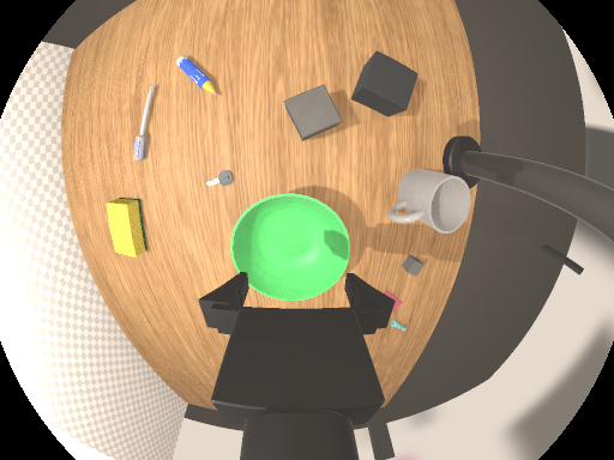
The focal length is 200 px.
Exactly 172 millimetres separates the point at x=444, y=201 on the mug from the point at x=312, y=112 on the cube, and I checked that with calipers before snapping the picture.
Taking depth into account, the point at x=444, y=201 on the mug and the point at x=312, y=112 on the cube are 172 millimetres apart.
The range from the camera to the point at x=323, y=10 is 131 millimetres.
